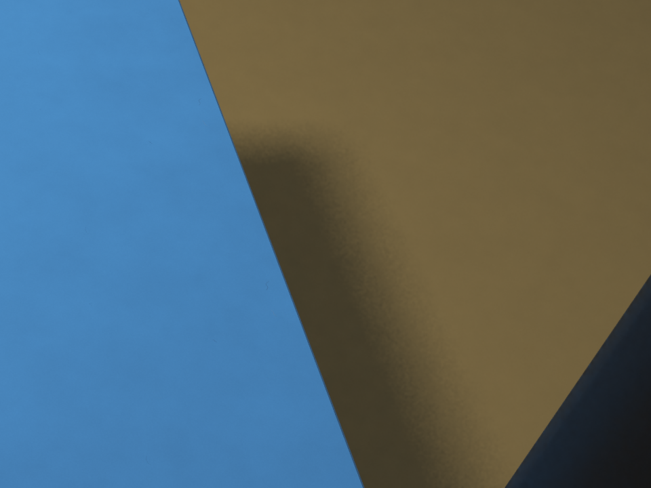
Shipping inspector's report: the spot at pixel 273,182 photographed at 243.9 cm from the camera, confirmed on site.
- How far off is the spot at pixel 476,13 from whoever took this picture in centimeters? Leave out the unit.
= 295.9
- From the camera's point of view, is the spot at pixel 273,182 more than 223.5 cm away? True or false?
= True.
